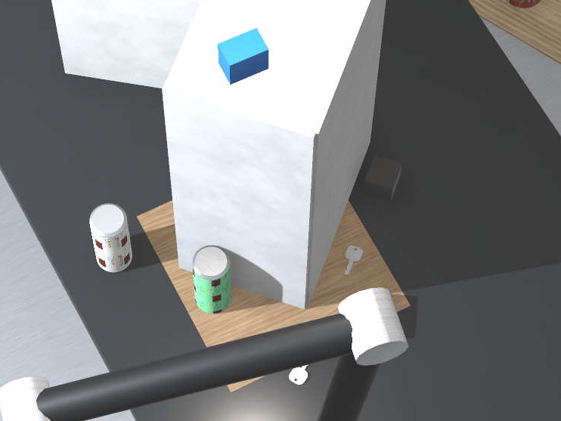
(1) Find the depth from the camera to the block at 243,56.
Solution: The block at 243,56 sits about 233 cm away.
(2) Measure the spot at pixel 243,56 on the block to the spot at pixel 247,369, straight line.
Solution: Roughly 39 cm.
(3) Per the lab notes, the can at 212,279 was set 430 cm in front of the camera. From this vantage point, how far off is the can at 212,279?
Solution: According to the information above, 430 cm.
